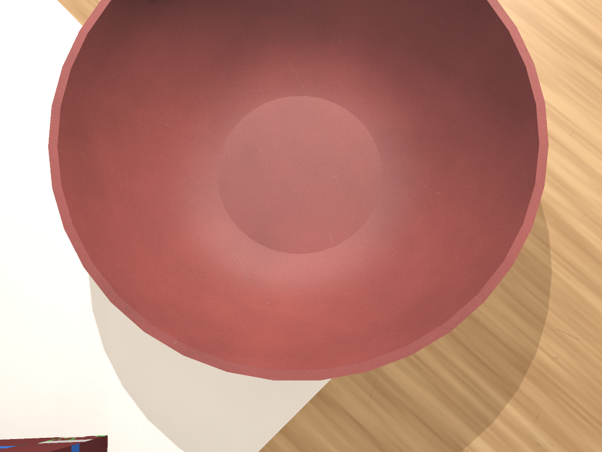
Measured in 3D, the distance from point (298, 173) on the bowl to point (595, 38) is 14 cm.
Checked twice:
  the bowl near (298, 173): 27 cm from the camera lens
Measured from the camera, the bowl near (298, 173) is 27 cm away.
